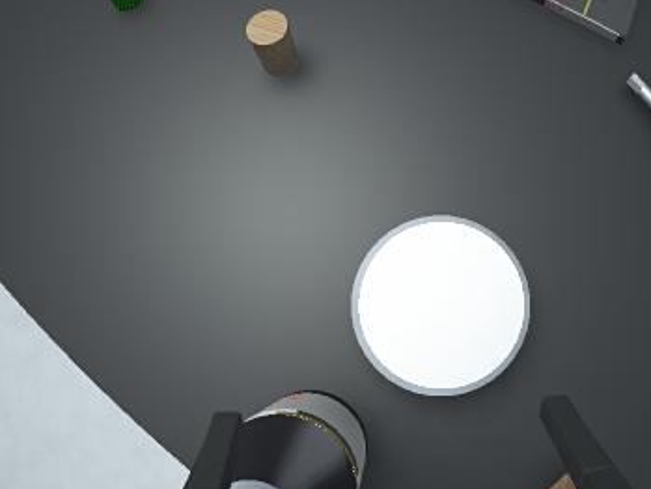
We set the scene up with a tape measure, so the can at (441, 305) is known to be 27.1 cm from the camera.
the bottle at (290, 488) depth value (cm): 17.5
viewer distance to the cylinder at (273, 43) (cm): 30.4
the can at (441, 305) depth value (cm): 27.1
